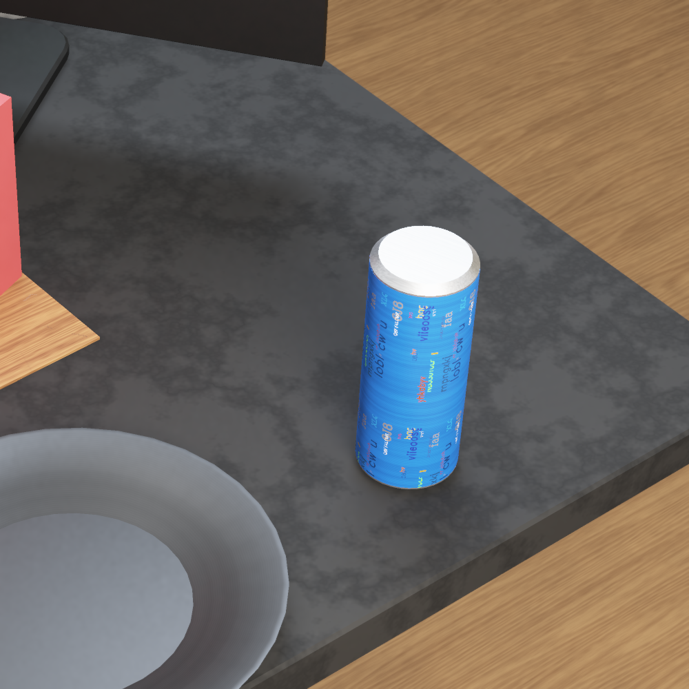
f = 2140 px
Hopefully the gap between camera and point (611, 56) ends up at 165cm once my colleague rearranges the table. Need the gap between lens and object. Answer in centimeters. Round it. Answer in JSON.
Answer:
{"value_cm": 272}
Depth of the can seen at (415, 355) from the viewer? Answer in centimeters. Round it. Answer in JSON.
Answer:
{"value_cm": 102}
